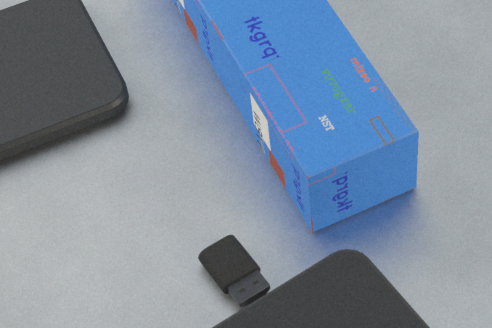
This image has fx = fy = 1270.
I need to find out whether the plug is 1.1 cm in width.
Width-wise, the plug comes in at 1.7 cm.
